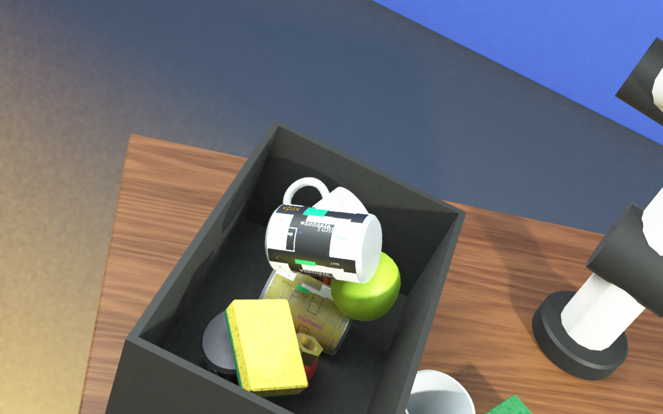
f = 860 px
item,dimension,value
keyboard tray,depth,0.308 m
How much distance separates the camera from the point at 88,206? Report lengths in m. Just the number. 2.161
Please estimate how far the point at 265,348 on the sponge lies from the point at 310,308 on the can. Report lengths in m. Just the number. 0.127
